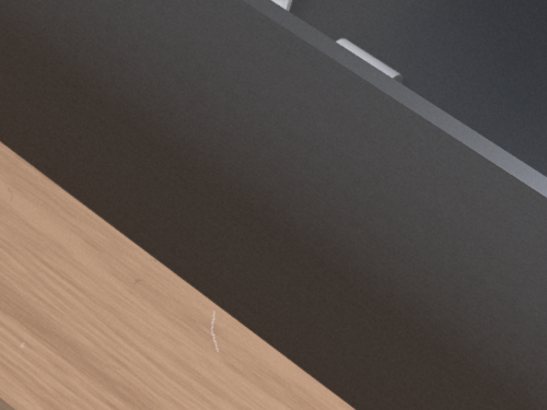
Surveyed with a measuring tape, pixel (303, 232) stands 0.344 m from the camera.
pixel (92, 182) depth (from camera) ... 0.416 m
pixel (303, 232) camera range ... 0.344 m
